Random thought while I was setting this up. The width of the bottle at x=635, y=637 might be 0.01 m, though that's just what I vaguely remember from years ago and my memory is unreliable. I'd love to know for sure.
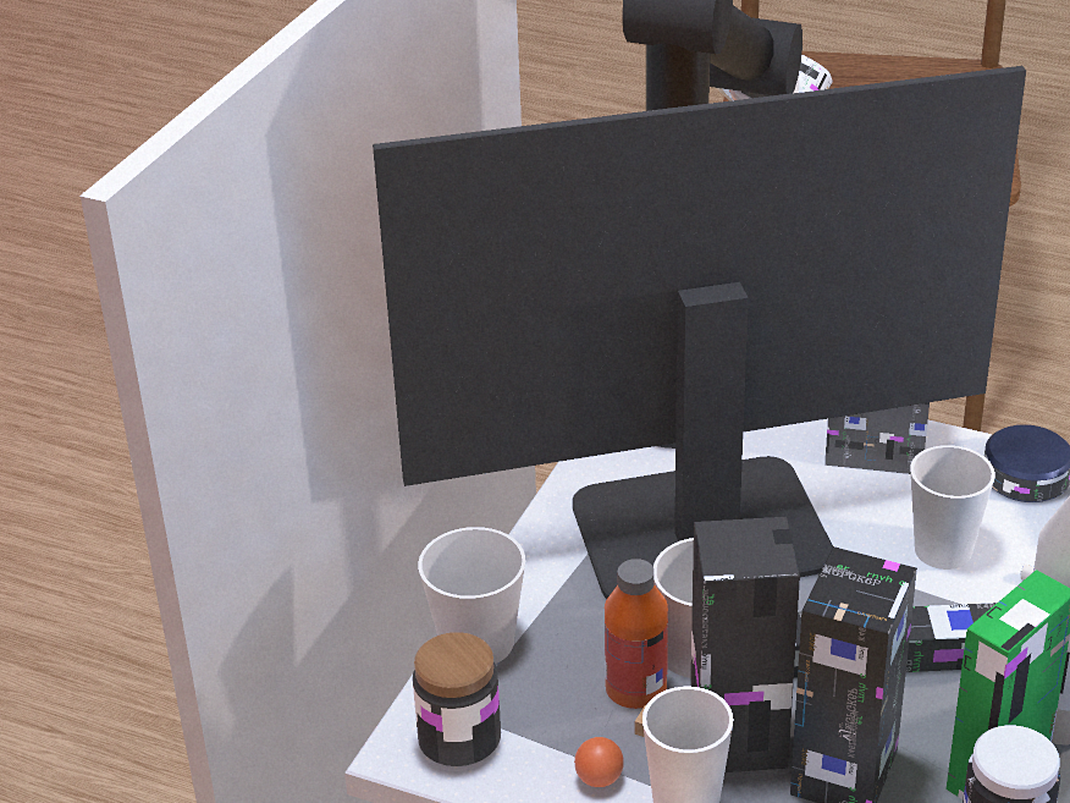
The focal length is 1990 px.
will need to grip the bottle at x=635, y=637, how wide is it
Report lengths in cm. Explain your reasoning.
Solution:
Distance ≈ 163.8 cm
Edges: (605, 633), (667, 633)
Apparent span = 667 - 605 = 62 px
Physical span = distance · apparent span / focal length = 163.8 · 62 / 1990 = 5.1 cm
